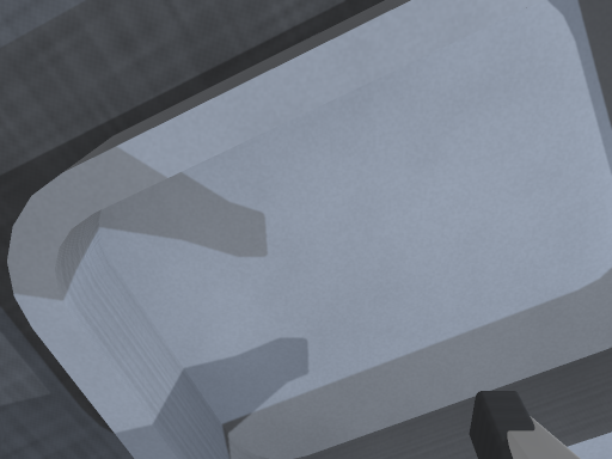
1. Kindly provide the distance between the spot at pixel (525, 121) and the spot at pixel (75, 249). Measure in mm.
around 85 millimeters
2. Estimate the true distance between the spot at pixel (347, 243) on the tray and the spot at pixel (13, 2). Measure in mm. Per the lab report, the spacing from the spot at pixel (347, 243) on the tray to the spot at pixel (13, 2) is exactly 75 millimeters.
75 millimeters
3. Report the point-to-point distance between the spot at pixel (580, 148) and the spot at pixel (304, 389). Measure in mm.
around 77 millimeters
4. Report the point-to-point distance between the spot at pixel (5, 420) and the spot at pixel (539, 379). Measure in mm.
around 126 millimeters
